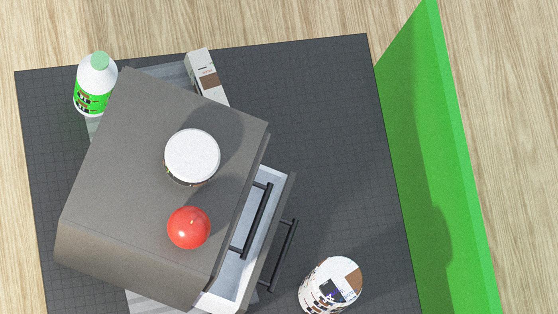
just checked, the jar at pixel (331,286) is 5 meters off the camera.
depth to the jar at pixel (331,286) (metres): 5
